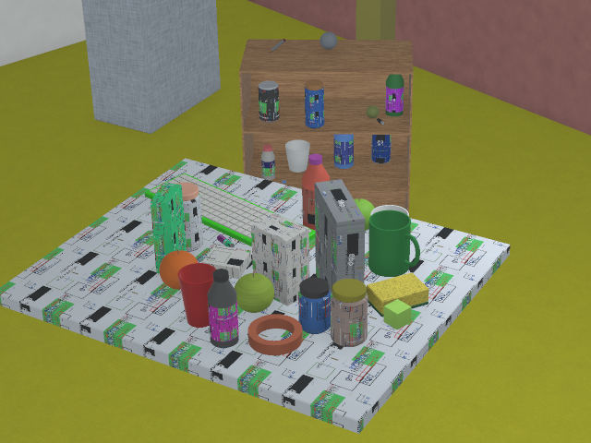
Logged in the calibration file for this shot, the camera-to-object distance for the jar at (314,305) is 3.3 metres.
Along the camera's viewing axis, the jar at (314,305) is 3.3 metres out.
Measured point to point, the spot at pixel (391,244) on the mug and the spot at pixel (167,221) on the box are 0.63 metres apart.
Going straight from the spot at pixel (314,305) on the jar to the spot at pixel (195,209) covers 0.56 metres.
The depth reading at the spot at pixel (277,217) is 3.48 metres.
